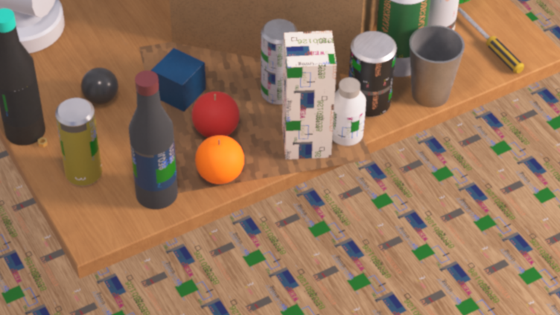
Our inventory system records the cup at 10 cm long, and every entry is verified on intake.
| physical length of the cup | 10 cm |
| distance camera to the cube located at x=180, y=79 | 159 cm |
